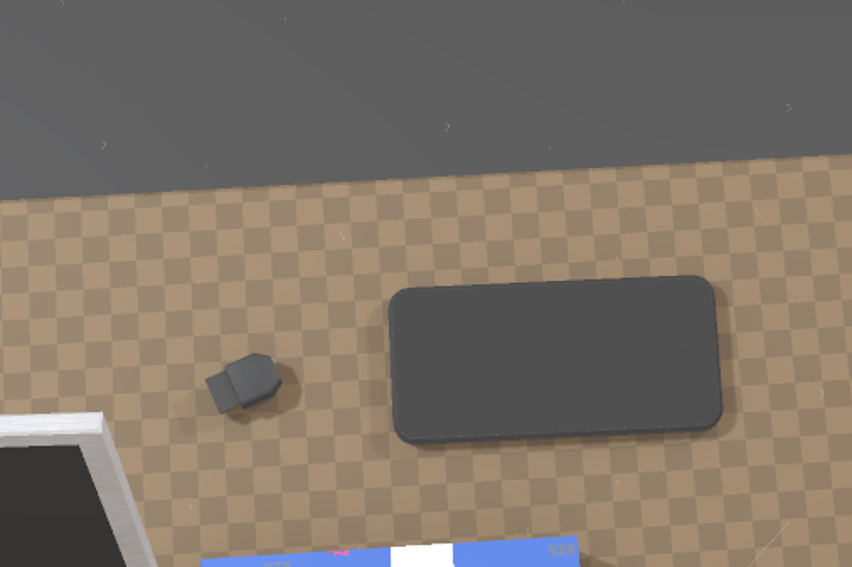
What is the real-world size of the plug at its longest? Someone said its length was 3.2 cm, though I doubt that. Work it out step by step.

Depth ≈ 84.3 cm
Edges: (212, 397), (276, 369)
Size in pixels = √((276 - 212)² + (397 - 369)²) = 70 px
Focal length ≈ 1940 px
Actual size = depth × size in pixels / focal length = 84.3 × 70 / 1940 = 3.0 cm
